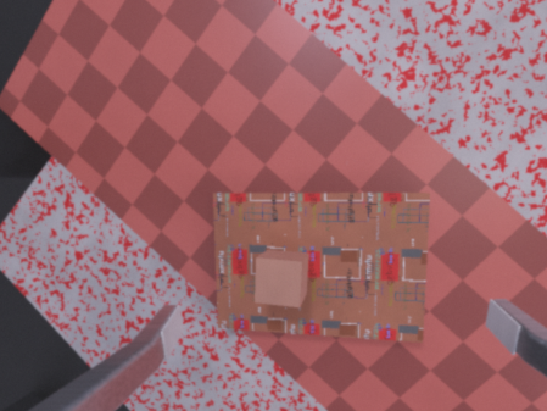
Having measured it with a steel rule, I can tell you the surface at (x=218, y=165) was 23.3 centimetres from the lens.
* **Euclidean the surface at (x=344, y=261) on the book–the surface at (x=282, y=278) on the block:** 4.2 centimetres.
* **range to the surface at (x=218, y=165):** 23.3 centimetres.
